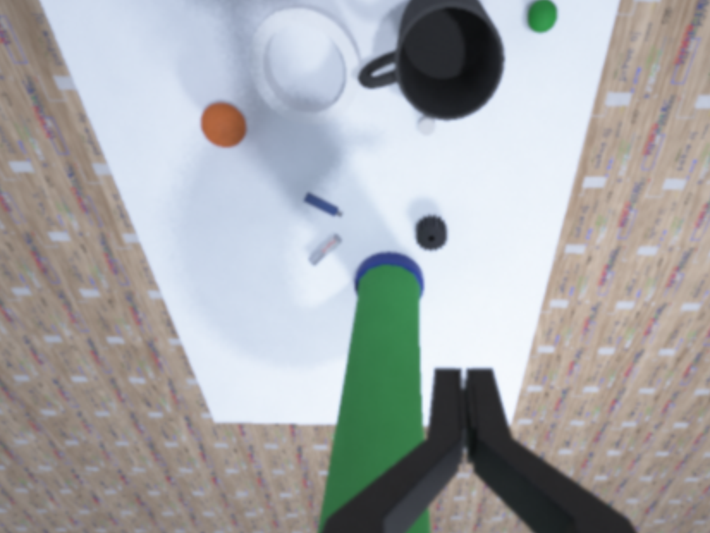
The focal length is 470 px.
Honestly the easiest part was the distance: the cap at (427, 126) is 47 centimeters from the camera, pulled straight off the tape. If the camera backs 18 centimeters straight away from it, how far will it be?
65 centimeters.
